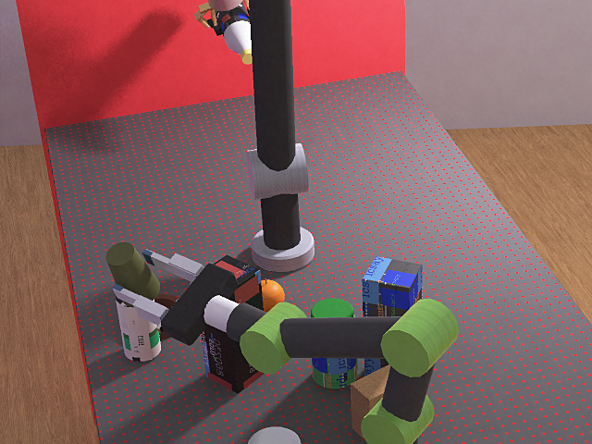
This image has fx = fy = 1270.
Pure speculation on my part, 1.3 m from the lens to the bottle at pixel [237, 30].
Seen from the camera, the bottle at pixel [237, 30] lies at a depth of 2.6 m.
